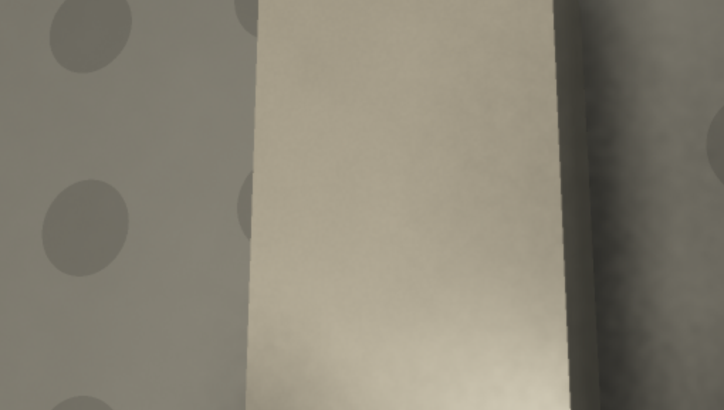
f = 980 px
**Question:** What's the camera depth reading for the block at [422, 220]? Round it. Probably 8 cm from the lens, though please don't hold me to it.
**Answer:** 17 cm.

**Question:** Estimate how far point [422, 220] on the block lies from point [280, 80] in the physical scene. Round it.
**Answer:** 4 cm.

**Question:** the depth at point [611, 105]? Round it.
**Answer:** 23 cm.

